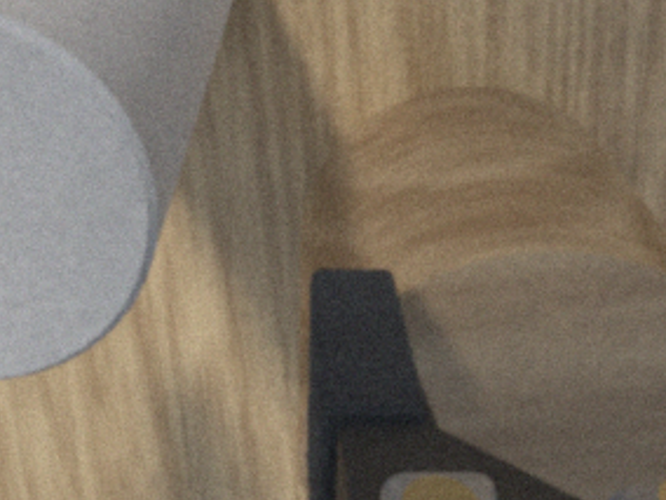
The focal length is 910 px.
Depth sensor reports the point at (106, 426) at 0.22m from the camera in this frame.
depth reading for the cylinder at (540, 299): 0.127m
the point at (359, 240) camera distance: 0.147m
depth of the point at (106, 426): 0.22m
